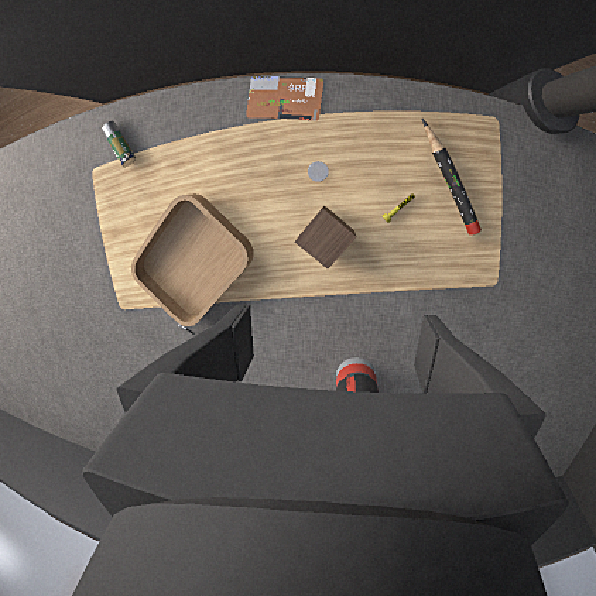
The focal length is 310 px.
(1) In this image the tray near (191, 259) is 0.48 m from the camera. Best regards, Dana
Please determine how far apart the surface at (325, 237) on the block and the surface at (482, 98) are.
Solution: 0.322 m
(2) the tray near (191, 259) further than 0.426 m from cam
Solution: Yes
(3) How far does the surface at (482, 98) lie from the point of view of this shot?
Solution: 0.339 m
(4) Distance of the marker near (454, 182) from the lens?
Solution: 0.374 m
